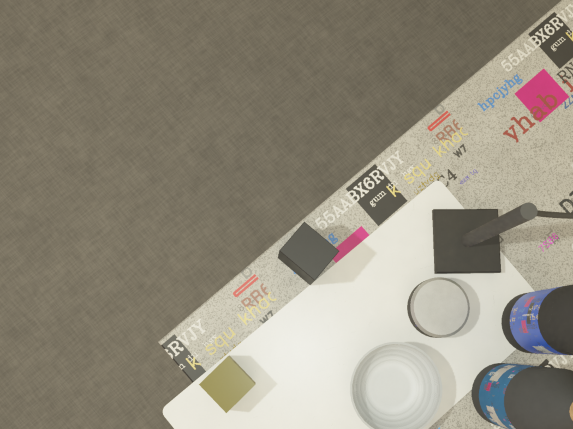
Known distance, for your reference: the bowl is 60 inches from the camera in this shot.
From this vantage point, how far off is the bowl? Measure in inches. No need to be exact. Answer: 60 inches
